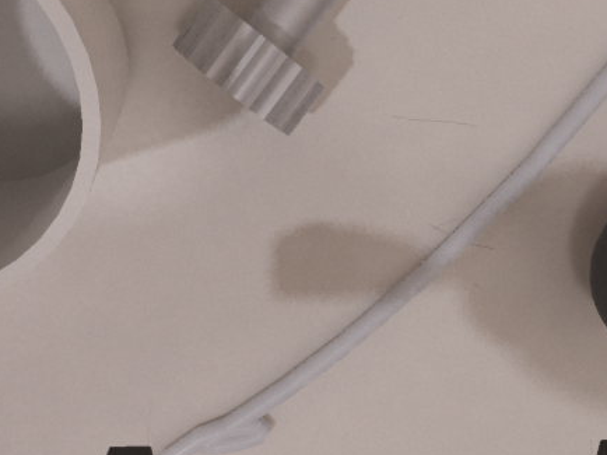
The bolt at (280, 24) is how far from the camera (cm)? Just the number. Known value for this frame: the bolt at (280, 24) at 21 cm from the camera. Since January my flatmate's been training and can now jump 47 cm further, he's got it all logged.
21
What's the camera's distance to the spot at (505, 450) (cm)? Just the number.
28.9
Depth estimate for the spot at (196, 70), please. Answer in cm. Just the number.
23.6
